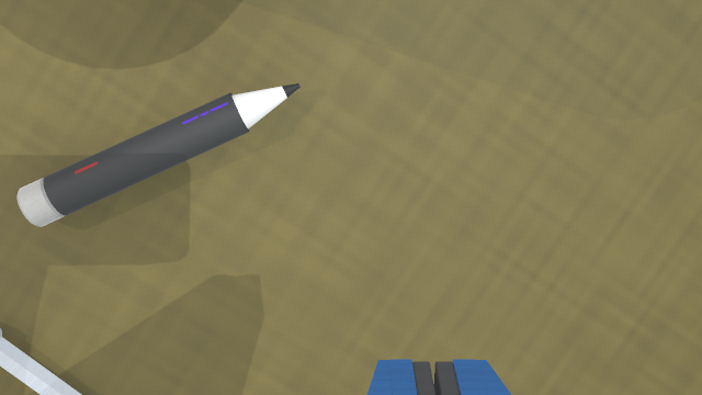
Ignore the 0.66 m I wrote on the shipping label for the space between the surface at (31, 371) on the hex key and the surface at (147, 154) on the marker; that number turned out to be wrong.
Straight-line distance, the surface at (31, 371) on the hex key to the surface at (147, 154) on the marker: 0.08 m.
